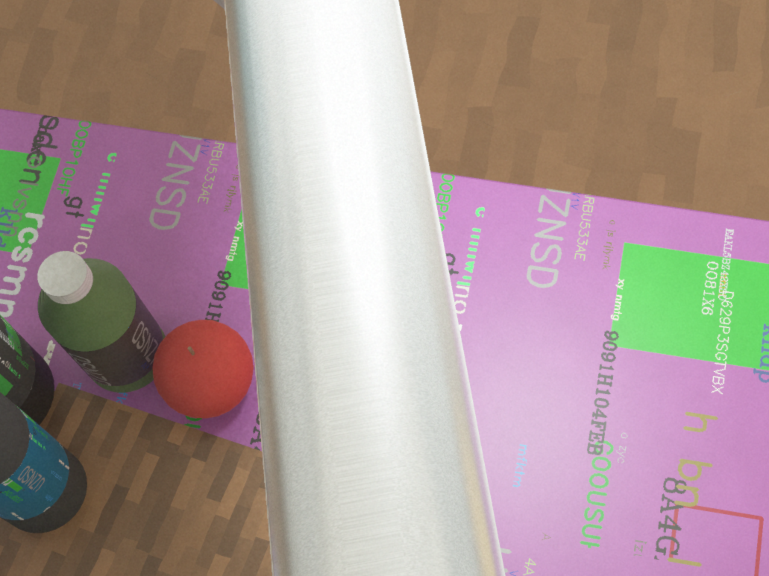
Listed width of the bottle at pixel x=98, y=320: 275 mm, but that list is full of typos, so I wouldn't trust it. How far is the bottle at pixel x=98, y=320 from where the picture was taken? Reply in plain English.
Estimated at 819 mm.

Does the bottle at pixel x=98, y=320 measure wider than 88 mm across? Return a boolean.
False

